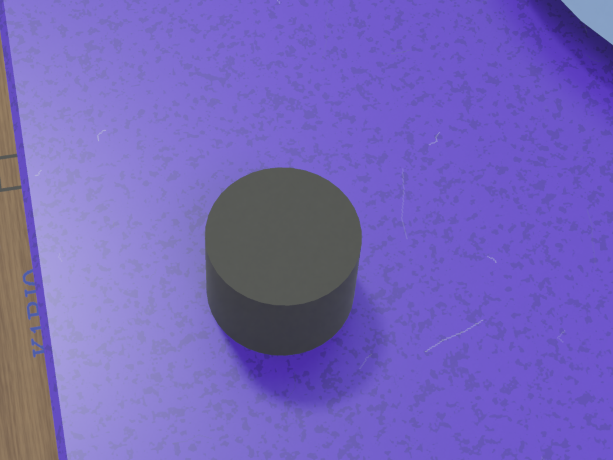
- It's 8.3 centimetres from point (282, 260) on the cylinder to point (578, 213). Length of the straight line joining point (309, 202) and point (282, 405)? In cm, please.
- 4.7 centimetres
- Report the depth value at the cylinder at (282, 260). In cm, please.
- 37.5 centimetres
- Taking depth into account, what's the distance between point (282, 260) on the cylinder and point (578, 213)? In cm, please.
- 8.3 centimetres
